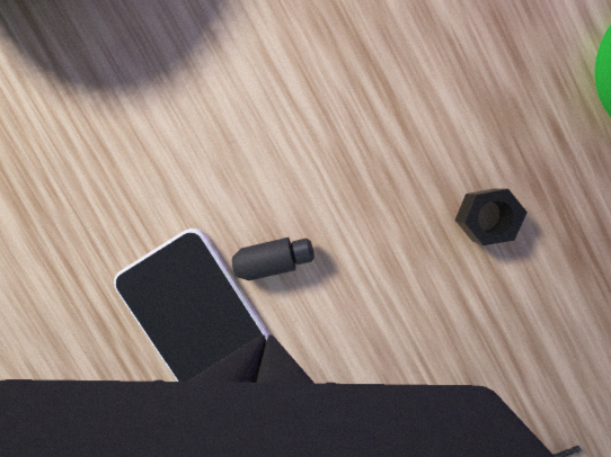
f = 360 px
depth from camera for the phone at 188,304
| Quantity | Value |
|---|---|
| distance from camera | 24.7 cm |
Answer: 24.7 cm
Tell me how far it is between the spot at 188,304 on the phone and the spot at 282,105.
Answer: about 14.9 cm
